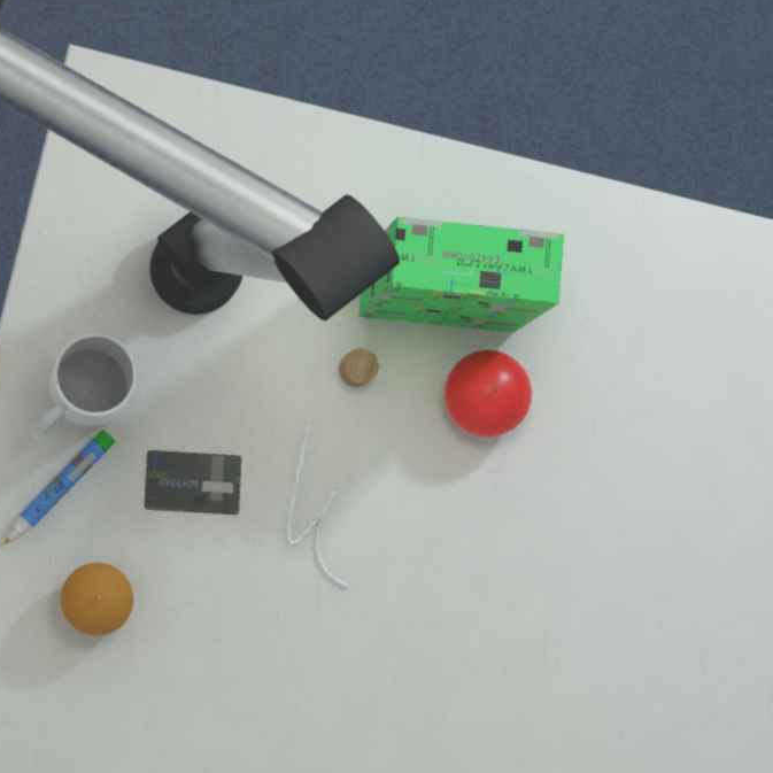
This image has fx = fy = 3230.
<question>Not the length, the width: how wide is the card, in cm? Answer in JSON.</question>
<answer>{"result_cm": 5}</answer>
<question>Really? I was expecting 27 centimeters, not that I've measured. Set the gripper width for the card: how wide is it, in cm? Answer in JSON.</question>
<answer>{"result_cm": 5}</answer>
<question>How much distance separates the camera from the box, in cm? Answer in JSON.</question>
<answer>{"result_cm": 273}</answer>
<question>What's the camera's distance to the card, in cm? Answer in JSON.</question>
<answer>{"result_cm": 291}</answer>
